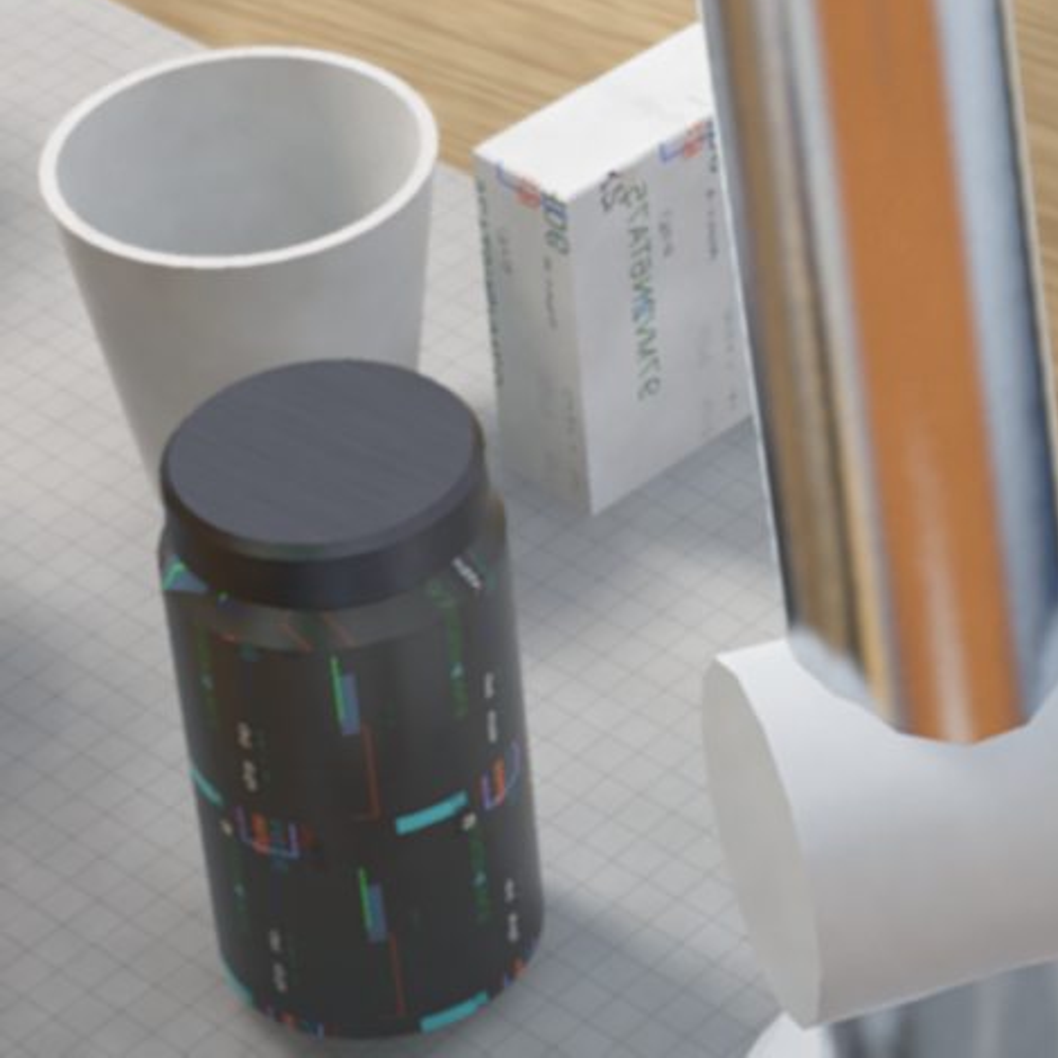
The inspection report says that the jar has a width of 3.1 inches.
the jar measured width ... 3.1 inches
